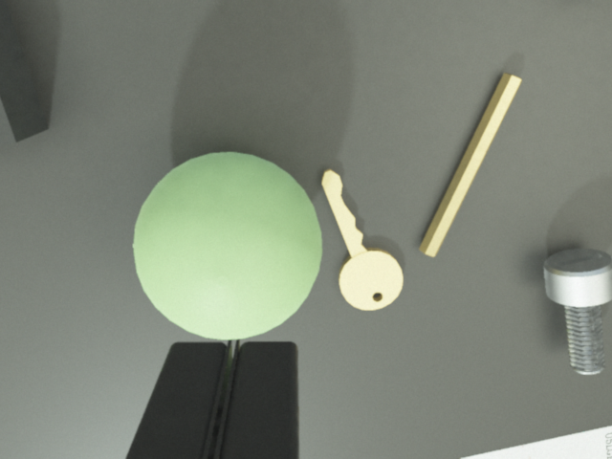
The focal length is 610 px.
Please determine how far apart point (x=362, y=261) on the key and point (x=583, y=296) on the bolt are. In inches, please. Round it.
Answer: 3 inches.
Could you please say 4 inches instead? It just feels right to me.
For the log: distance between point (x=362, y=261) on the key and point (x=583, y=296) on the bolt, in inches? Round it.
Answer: 3 inches.
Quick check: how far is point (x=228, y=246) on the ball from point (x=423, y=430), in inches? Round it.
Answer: 5 inches.
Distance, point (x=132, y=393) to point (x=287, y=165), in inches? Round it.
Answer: 4 inches.
